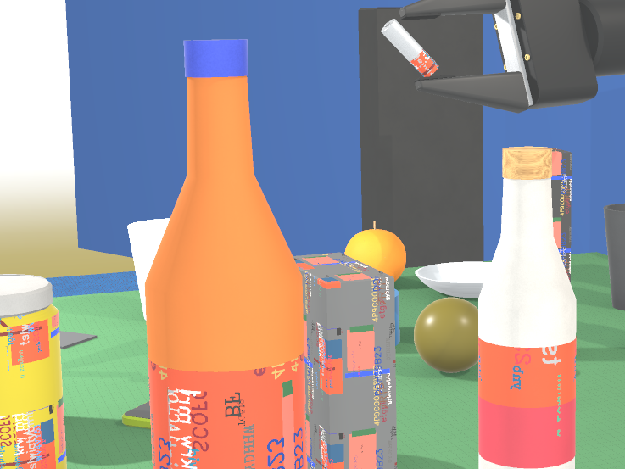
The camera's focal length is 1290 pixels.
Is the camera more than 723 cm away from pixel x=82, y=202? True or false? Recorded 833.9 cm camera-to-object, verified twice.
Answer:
True.
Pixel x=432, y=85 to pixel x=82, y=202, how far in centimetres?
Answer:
718.6 cm
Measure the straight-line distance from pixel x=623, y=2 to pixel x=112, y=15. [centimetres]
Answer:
668.9 cm
